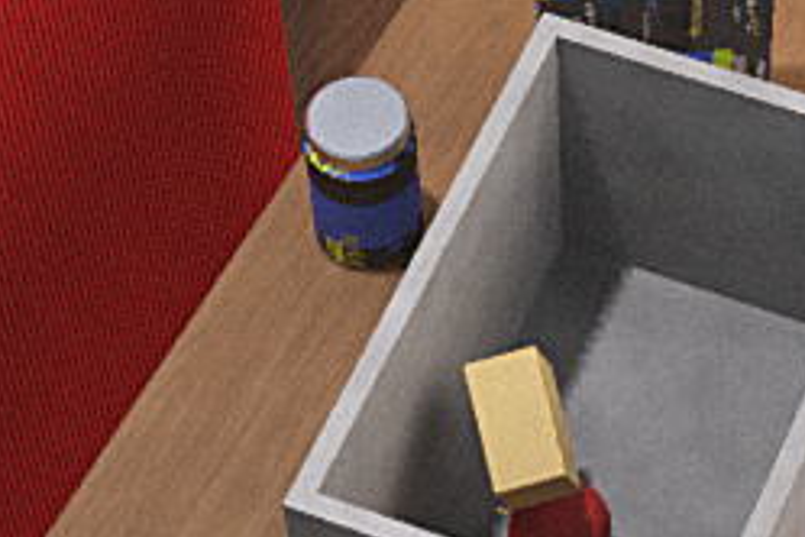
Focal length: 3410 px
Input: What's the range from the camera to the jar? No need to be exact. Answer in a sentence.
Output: The camera is 7 feet from the jar.
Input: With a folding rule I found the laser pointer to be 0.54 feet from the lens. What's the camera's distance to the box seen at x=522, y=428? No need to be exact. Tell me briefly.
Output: 7 feet or so.
